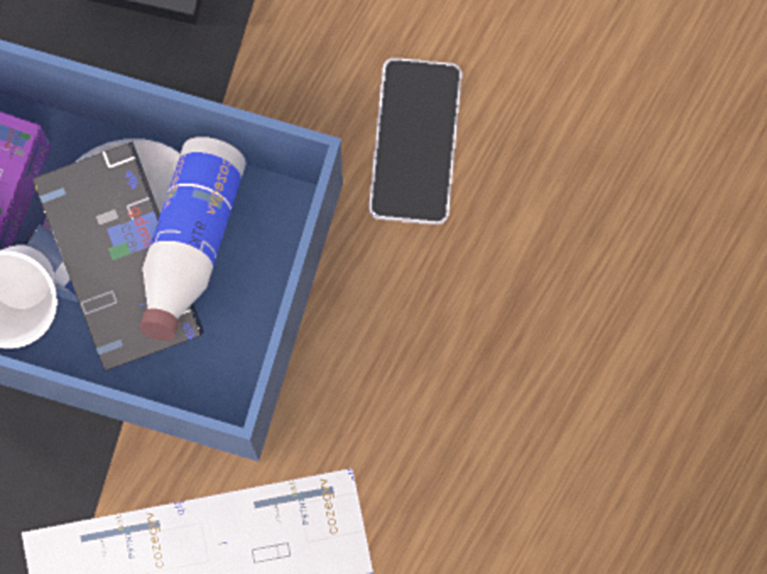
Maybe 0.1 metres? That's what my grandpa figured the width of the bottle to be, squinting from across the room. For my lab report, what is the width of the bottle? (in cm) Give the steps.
Distance from the camera ≈ 252.1 cm
Edge pixels: (155, 229), (216, 249)
Size in the image = √((216 − 155)² + (249 − 229)²) = 64 px
Focal length ≈ 3050 px
True size = distance from the camera × size in the image / focal length = 252.1 × 64 / 3050 = 5.3 cm
